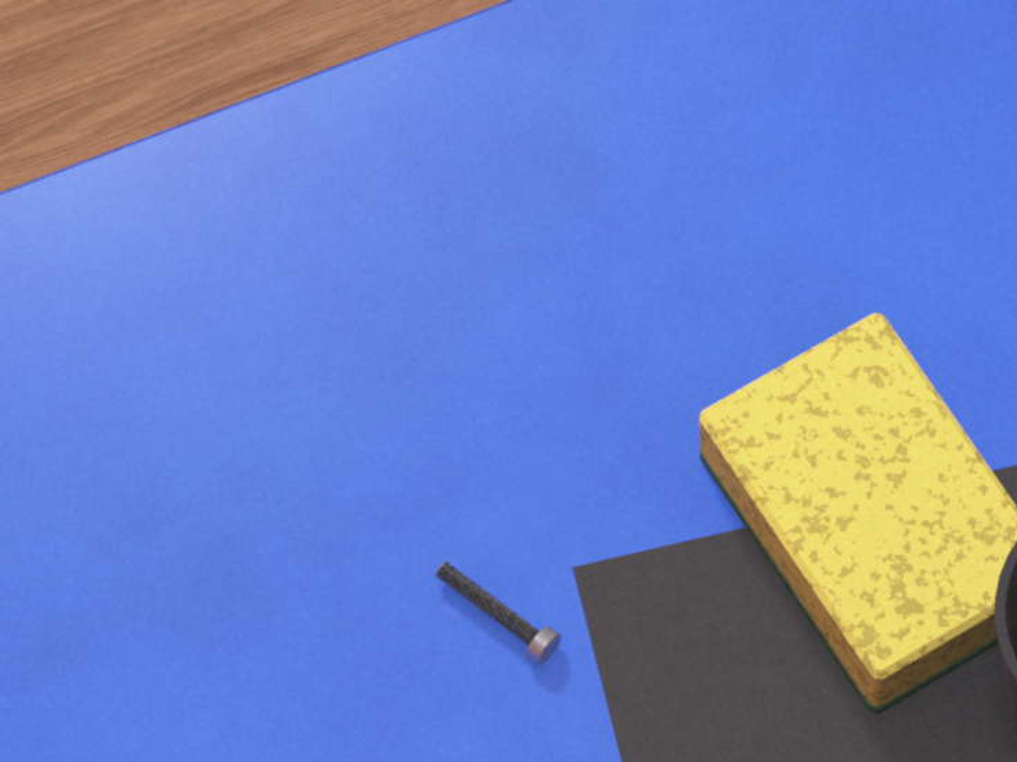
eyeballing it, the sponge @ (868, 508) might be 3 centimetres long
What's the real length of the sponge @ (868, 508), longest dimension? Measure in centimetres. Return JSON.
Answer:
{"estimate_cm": 10}
